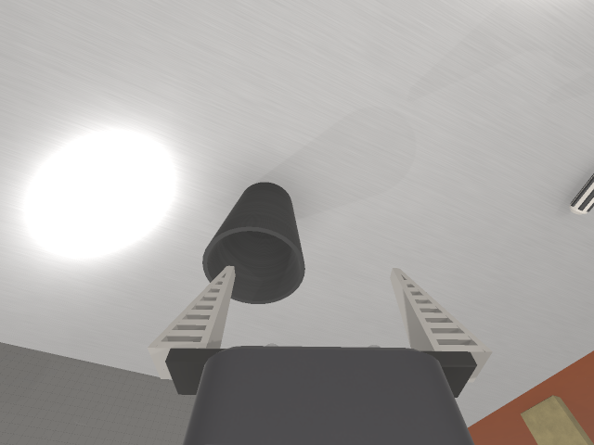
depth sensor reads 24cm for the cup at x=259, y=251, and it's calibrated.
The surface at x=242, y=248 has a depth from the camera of 23.4cm.
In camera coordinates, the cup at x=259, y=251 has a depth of 24cm.
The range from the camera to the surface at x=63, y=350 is 37.3cm.
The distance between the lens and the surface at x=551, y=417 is 172.2cm.
